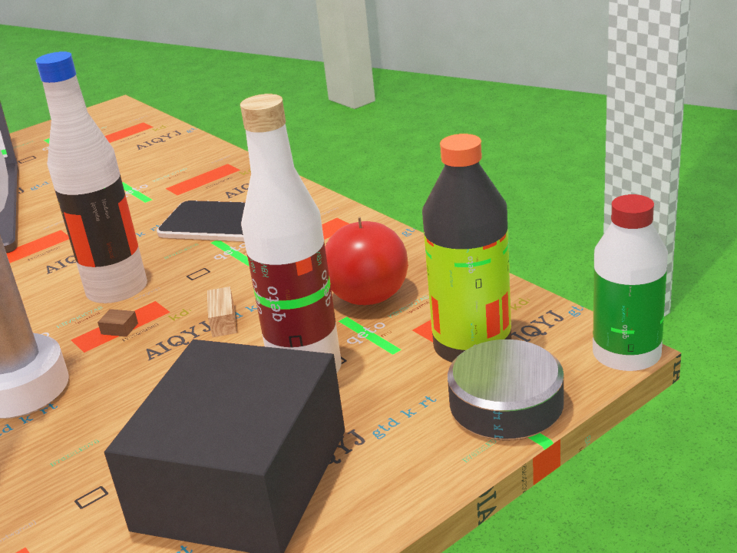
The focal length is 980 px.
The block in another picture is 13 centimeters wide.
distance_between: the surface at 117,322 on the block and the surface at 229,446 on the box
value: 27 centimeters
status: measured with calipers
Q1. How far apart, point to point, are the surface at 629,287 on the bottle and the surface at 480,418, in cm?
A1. Straight line: 13.6 centimeters.

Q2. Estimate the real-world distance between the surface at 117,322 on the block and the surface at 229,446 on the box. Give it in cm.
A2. 27 centimeters, as you mentioned.

